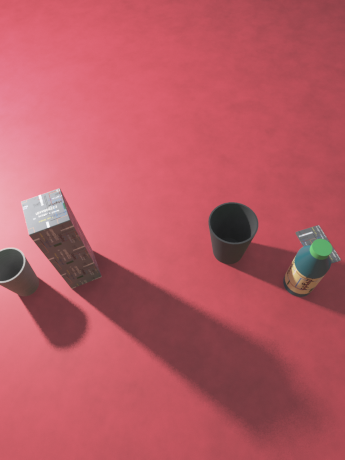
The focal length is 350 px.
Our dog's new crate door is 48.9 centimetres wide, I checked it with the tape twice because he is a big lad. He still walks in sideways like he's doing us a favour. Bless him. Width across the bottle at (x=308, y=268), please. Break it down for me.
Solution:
Distance ≈ 57.7 cm
Opposite edges: (295, 256), (322, 277)
Apparent size = √((322 - 295)² + (277 - 256)²) = 34 px
Real size = distance × apparent size / focal length = 57.7 × 34 / 350 = 5.6 cm
